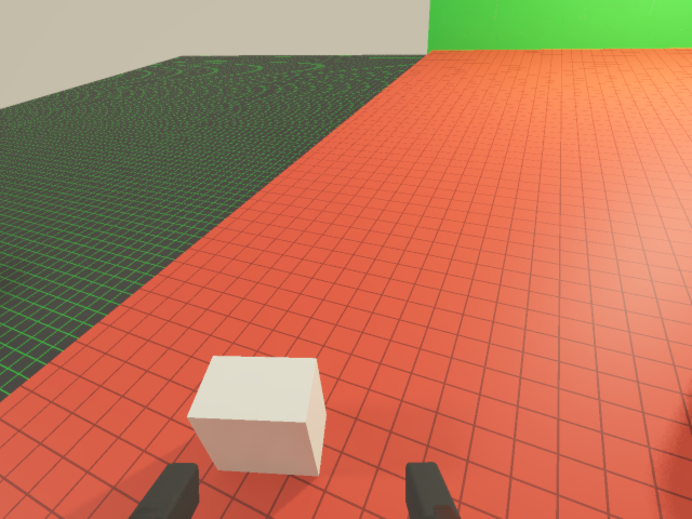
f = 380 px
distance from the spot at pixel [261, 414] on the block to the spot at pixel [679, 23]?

1.015 meters

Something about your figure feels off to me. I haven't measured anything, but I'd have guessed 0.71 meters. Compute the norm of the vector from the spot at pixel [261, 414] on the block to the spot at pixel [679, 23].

1.015 meters

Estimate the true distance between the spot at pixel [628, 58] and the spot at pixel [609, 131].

0.404 meters

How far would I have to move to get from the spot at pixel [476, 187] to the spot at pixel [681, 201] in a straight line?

0.162 meters

